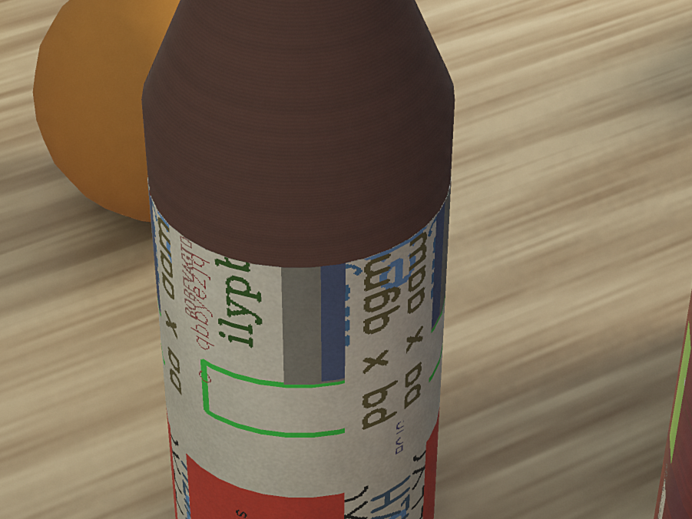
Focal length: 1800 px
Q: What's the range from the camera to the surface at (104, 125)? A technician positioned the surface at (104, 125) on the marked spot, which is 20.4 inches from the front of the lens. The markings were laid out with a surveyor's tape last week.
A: 20.4 inches.
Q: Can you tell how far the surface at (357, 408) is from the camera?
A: About 15.2 inches.
